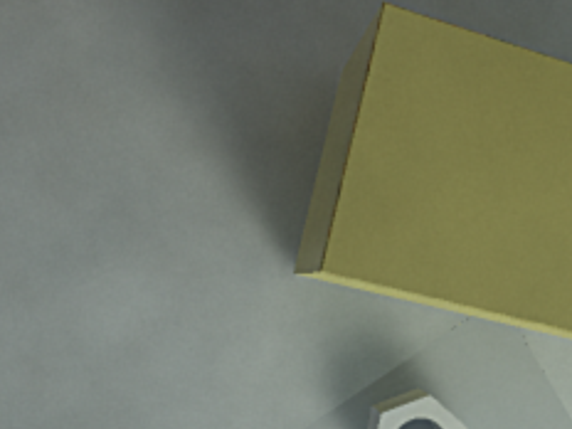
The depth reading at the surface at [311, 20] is 33.8 centimeters.
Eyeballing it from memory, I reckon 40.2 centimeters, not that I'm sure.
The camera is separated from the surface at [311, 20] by 33.8 centimeters.
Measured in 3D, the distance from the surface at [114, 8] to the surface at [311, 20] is 8.1 centimeters.
